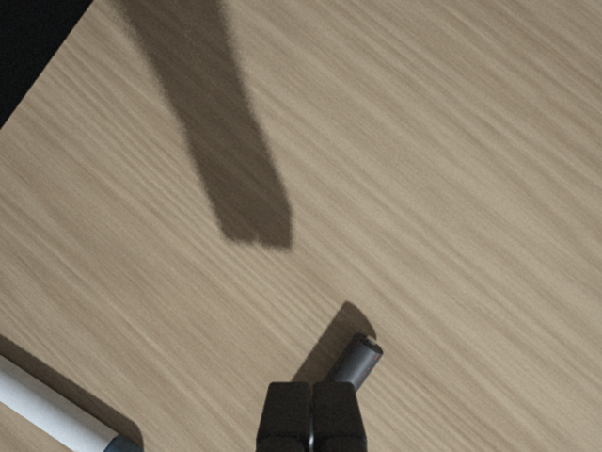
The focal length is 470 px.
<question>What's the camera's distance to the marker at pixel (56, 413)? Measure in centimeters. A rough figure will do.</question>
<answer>16</answer>
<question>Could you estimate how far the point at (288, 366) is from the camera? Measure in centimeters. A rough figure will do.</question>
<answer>16</answer>
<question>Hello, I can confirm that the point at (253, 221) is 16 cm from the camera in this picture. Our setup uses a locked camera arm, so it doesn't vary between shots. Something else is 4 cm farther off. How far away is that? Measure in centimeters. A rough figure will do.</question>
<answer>20</answer>
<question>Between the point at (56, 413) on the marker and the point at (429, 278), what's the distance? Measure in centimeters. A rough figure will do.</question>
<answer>13</answer>
